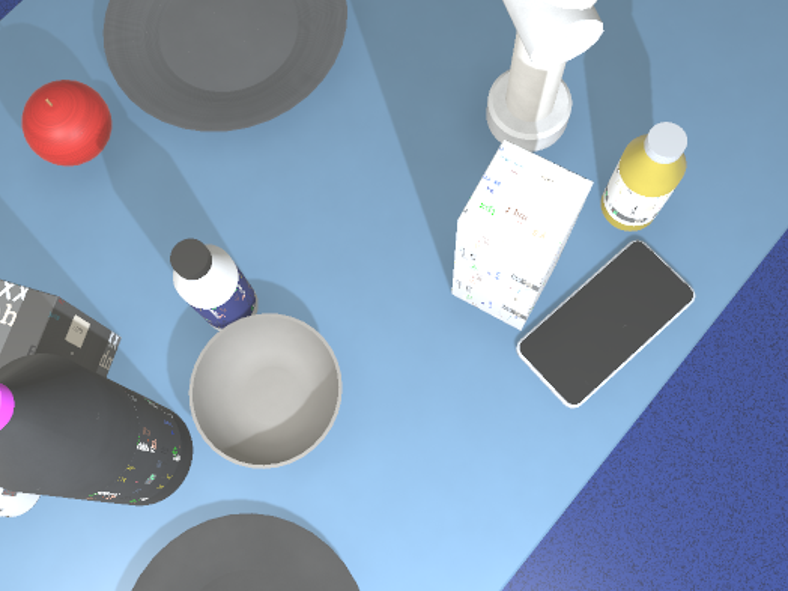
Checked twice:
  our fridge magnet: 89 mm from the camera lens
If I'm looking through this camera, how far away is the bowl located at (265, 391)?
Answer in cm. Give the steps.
Actual size ≈ 13.2 cm
Opposite edges: (210, 446), (320, 335)
Apparent size = √((320 - 210)² + (446 - 335)²) = 156 px
Focal length ≈ 900 px
Distance from the camera = focal length · actual size / apparent size = 900 · 13.2 / 156 = 76.2 cm
